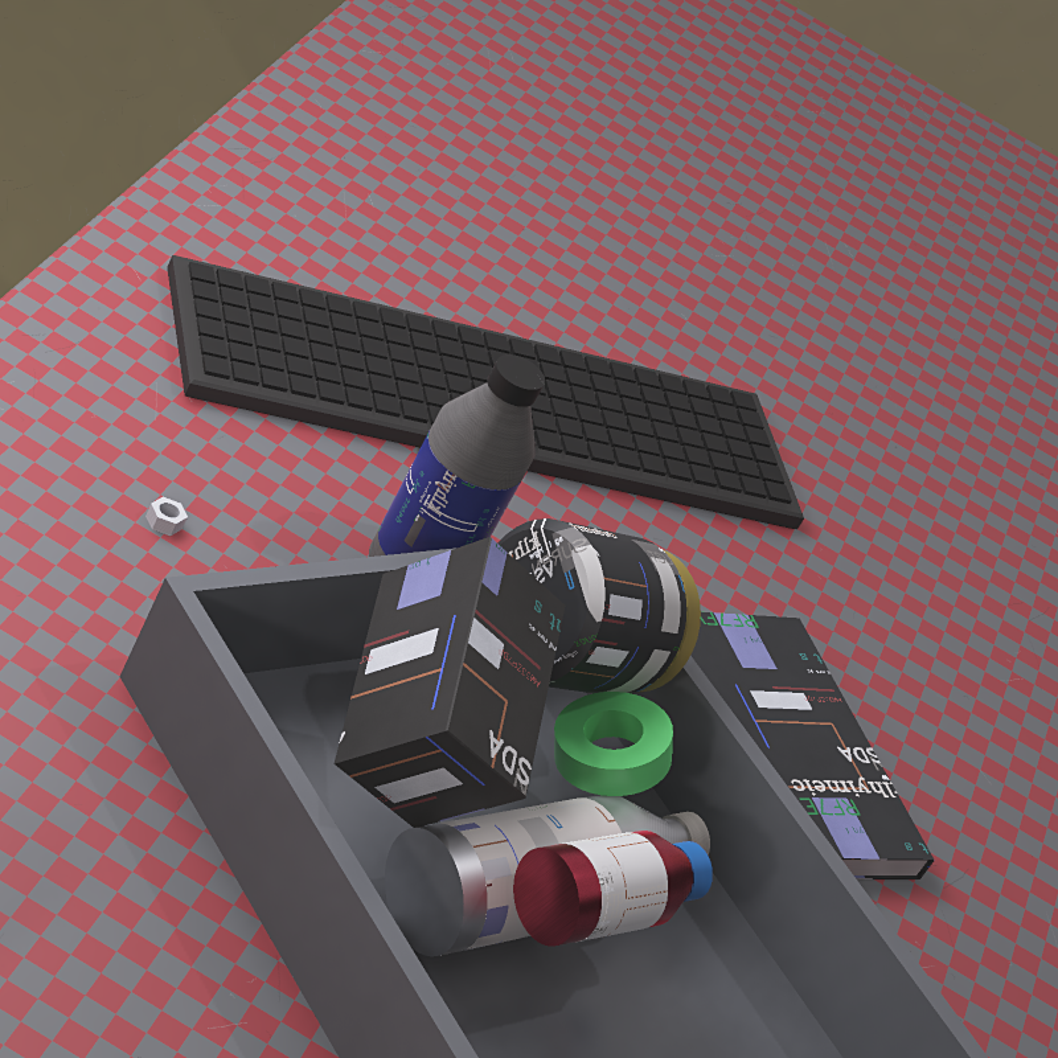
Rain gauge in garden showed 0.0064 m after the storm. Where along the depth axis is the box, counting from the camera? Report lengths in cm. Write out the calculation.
Physical size ~ 9.5 cm
Edge pixels: (360, 663), (545, 702)
Size in pixels = sqrt((545 - 360)**2 + (702 - 663)**2) = 189 px
Focal length ~ 2670 px
Depth = focal length * physical size / size in pixels = 2670 * 9.5 / 189 = 134.2 cm
